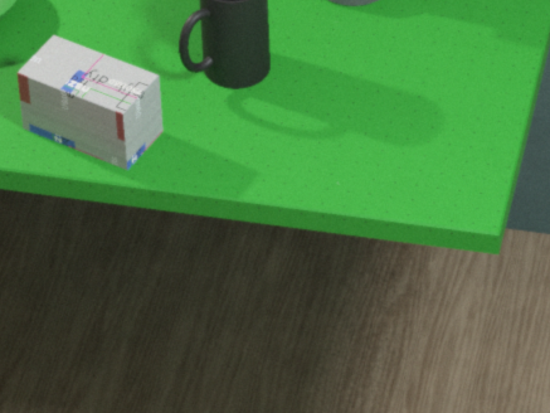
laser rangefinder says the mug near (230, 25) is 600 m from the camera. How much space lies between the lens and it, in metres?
About 3.4 m, going by the photo. Is 600 m a typo?
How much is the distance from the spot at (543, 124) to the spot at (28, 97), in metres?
1 m.
